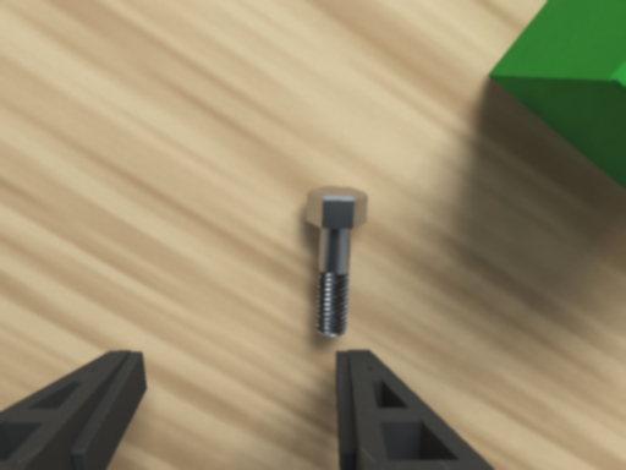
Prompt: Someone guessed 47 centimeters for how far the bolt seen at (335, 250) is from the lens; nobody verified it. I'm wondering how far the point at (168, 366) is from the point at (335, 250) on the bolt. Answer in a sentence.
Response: A straight line from the point at (335, 250) on the bolt to the point at (168, 366) would be 4.4 centimeters long.

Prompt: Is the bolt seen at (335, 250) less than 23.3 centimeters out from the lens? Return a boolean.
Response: True

